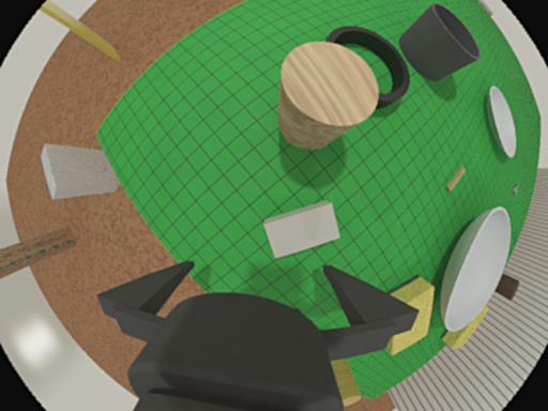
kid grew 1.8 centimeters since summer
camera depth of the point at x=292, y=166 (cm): 16
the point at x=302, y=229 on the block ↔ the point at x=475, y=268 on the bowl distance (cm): 32.3
